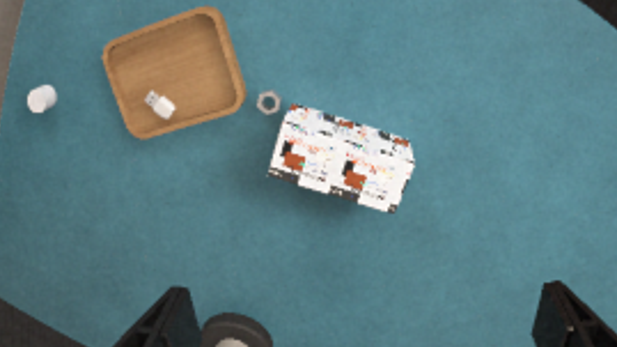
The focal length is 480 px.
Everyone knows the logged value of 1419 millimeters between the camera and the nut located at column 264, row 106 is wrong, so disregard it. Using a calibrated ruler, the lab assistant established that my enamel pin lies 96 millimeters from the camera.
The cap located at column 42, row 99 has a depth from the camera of 434 millimeters.
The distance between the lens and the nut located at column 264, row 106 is 429 millimeters.
